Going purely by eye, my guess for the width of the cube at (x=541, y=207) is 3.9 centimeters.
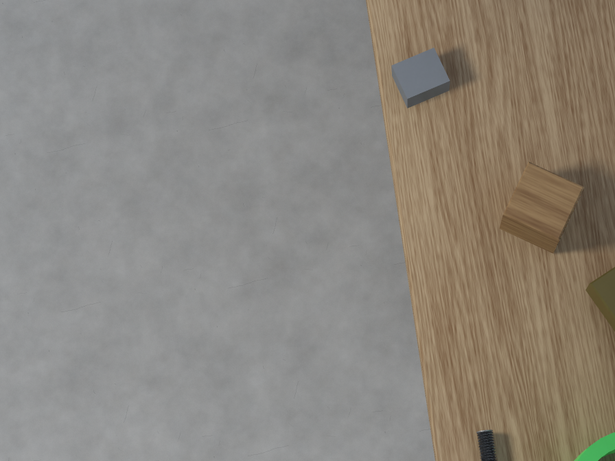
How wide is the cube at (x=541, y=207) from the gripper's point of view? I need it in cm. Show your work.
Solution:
Distance: about 101.8 cm
Edges: (513, 194), (568, 220)
Size in pixels = sqrt((568 - 513)^2 + (220 - 194)^2) = 61 px
Focal length: about 1460 px
Real size = distance * size in pixels / focal length = 101.8 * 61 / 1460 = 4.3 cm
